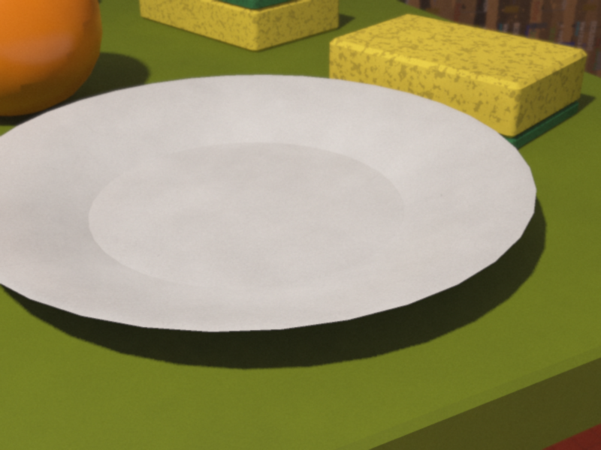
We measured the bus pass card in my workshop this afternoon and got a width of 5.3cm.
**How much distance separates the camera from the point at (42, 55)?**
33.8cm

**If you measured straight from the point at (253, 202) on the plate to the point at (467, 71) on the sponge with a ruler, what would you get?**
11.1cm

